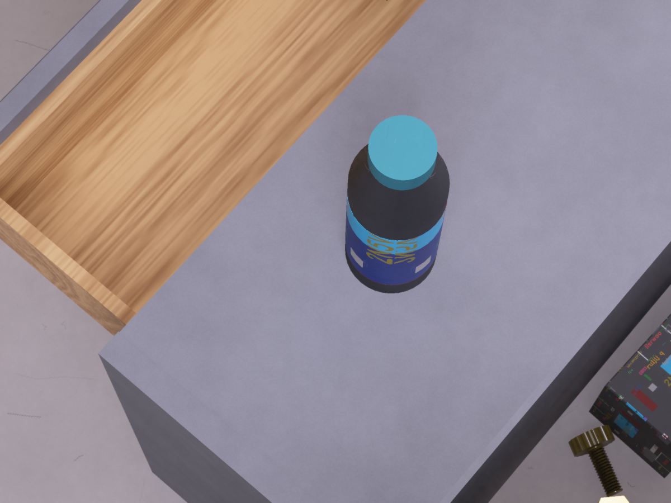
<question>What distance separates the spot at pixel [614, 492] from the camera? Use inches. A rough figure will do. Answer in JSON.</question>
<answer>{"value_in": 47}</answer>
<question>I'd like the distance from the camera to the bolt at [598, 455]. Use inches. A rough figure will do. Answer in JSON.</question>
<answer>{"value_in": 48}</answer>
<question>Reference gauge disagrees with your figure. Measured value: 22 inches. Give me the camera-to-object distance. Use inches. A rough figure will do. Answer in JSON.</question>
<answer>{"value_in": 22}</answer>
